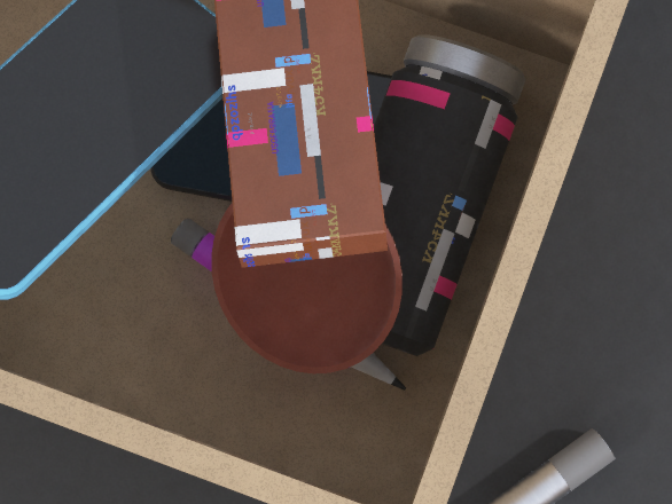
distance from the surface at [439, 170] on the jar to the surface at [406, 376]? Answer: 11.4 centimeters
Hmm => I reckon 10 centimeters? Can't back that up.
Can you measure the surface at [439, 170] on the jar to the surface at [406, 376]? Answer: 11.4 centimeters
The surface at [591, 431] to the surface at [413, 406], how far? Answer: 8.6 centimeters
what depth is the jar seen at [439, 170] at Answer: 88.9 centimeters
